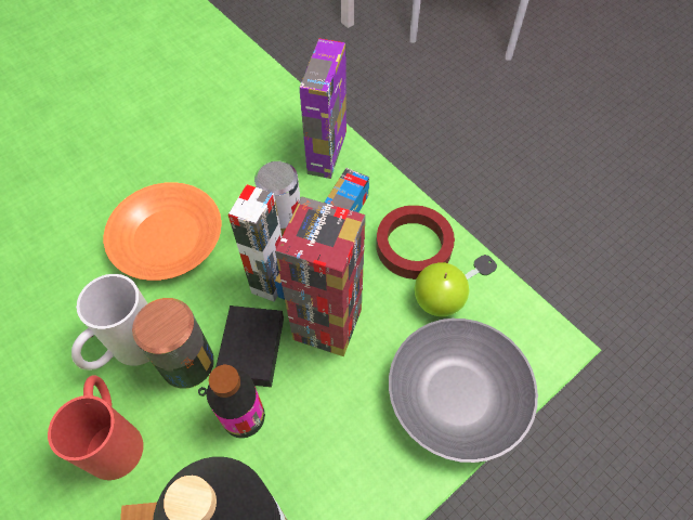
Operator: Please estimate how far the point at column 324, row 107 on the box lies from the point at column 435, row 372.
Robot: They're about 14.3 in apart.
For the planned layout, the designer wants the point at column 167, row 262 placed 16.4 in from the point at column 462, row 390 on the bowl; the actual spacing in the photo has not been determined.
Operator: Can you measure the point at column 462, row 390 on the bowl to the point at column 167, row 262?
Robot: roughly 16.8 in
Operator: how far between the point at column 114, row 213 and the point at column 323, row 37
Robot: Looks like 70.2 in.
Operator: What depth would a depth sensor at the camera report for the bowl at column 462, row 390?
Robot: Depth: 28.8 in.
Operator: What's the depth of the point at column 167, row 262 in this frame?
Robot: Roughly 32.4 in from the viewpoint.
